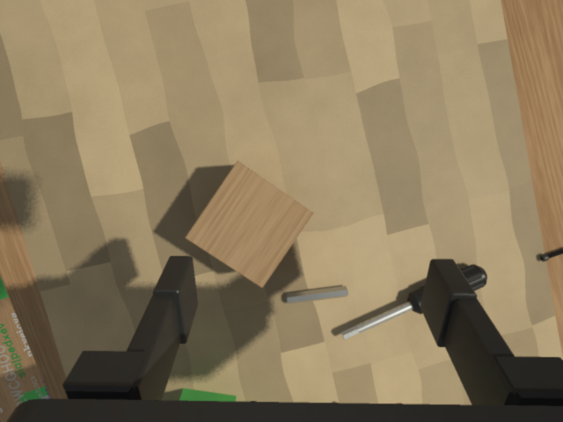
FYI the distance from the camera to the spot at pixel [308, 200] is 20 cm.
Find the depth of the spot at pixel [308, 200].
20 cm
